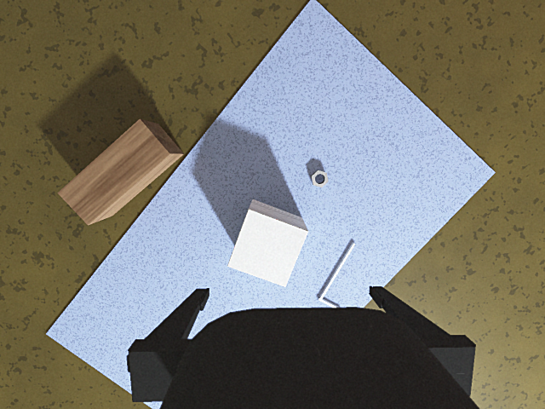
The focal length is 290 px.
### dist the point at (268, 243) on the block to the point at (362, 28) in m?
About 0.182 meters.

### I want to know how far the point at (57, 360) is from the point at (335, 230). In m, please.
About 0.289 meters.

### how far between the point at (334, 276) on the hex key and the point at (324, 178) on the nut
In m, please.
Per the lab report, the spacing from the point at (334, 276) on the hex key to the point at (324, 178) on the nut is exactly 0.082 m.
0.082 meters.

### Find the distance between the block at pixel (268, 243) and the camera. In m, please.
About 0.197 meters.

